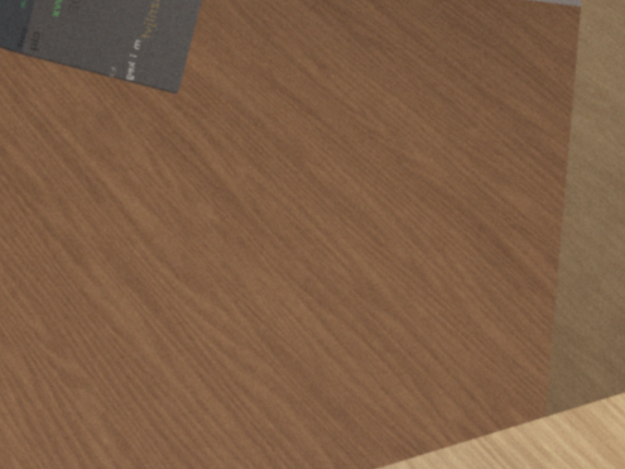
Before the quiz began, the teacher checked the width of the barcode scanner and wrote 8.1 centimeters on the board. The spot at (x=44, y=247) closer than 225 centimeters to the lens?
No

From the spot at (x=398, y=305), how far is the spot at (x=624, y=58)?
My estimate is 73.7 centimeters.

